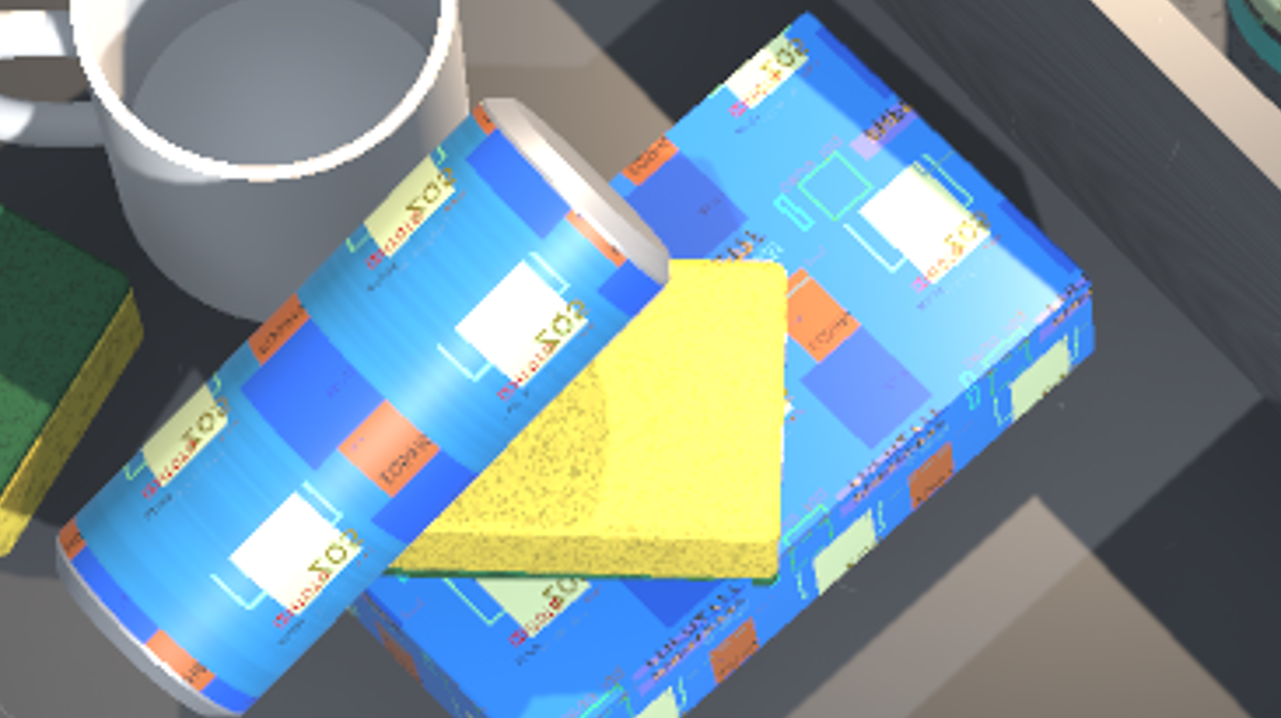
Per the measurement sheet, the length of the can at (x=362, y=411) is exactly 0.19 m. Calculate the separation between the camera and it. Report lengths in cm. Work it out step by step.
Actual size = 19.0 cm, as given
Edge pixels: (121, 651), (594, 173)
Apparent size = √((594 − 121)² + (651 − 173)²) = 672 px
Focal length ≈ 6040 px
Distance from the camera = focal length × actual size / apparent size = 6040 × 19.0 / 672 = 170.8 cm
